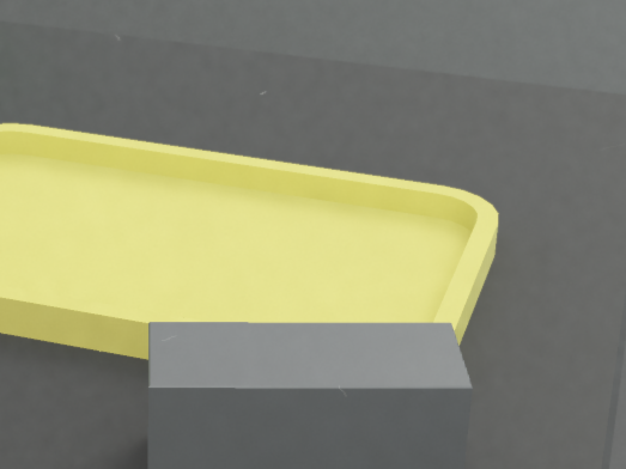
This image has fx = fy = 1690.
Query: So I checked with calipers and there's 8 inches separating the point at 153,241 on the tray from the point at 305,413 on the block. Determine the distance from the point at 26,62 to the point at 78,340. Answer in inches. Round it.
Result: 13
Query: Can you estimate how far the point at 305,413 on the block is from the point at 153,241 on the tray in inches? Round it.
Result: 8
